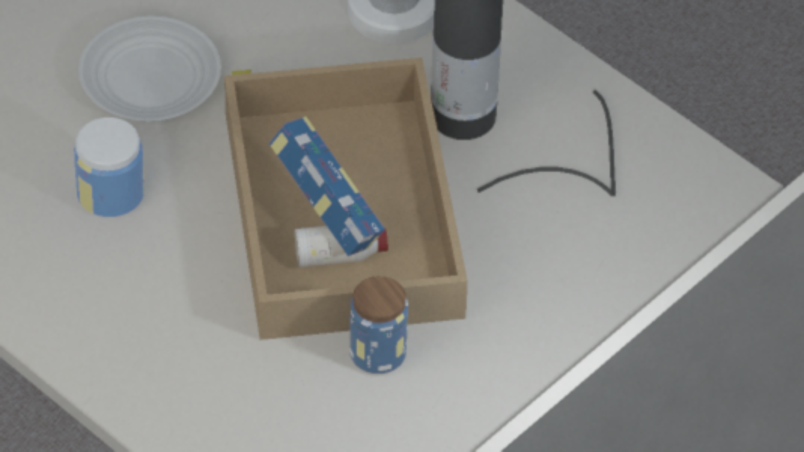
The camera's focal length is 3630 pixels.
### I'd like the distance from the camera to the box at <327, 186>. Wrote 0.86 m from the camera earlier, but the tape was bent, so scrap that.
4.54 m

